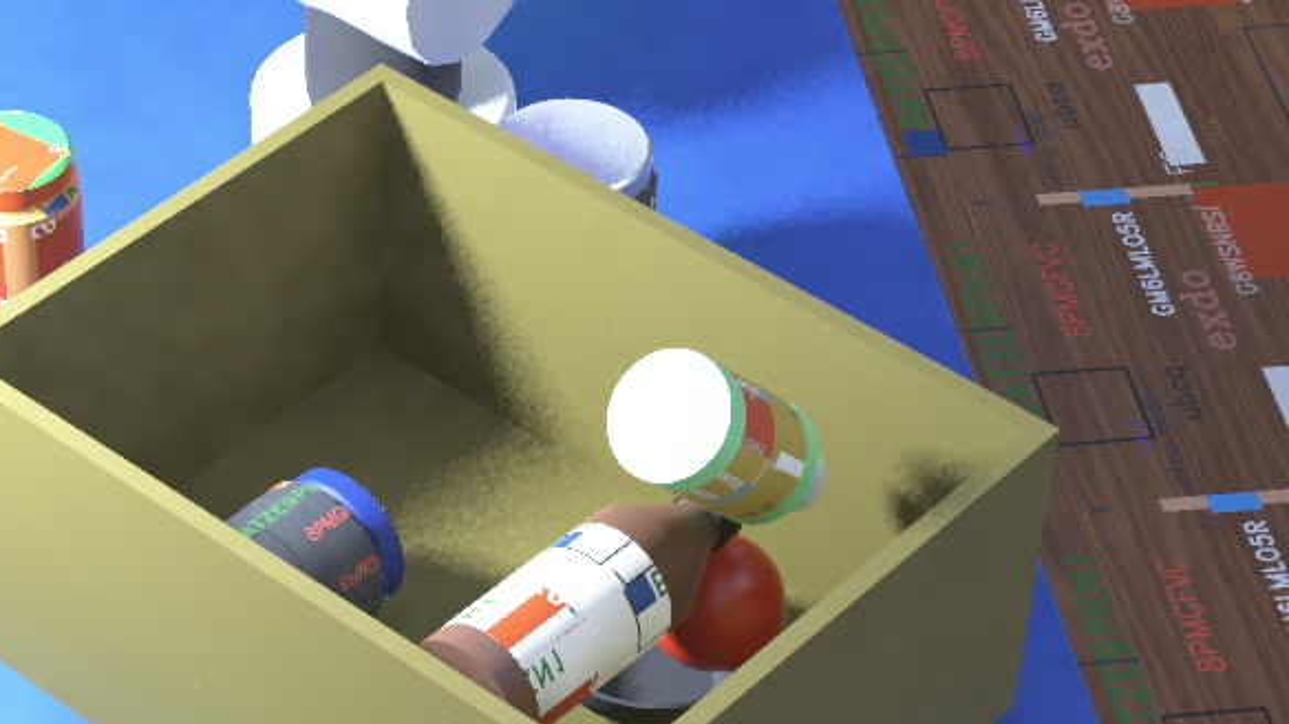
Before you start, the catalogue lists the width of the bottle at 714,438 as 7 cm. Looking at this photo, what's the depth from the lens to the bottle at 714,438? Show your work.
Real size = 7.0 cm (from the question)
Edges: (689, 499), (748, 381)
Size in the image = sqrt((748 - 689)^2 + (499 - 381)^2) = 132 px
Focal length: about 3790 px
Distance from the camera = focal length * real size / size in the image = 3790 * 7.0 / 132 = 201.0 cm
